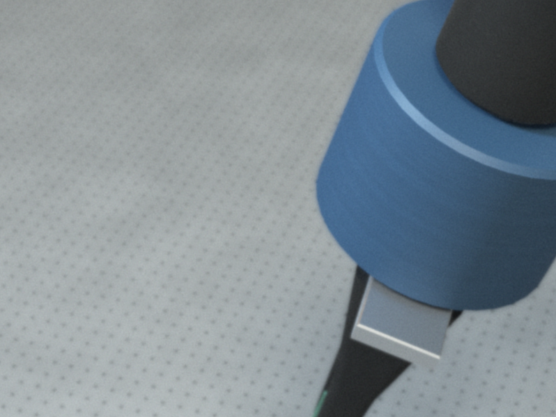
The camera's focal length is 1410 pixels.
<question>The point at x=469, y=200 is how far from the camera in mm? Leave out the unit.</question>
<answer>351</answer>
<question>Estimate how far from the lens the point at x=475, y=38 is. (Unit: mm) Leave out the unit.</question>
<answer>344</answer>
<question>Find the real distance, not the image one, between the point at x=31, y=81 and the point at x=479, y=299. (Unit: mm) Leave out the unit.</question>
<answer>1053</answer>
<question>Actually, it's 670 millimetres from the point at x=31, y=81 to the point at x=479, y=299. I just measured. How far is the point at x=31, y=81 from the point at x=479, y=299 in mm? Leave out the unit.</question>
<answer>670</answer>
